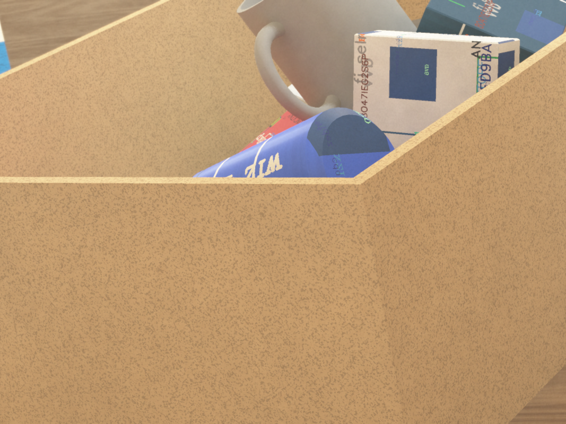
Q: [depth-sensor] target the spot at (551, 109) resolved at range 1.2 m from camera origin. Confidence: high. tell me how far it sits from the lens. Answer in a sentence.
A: The distance between the lens and the spot at (551, 109) is 1.2 m.
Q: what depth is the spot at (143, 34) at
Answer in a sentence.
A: The camera is separated from the spot at (143, 34) by 1.589 m.
